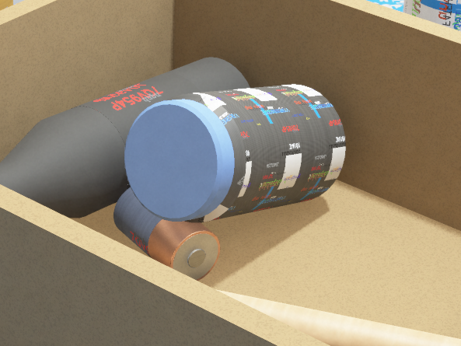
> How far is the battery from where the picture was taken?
~32.9 inches
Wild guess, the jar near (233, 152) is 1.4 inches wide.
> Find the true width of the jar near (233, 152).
~2.7 inches
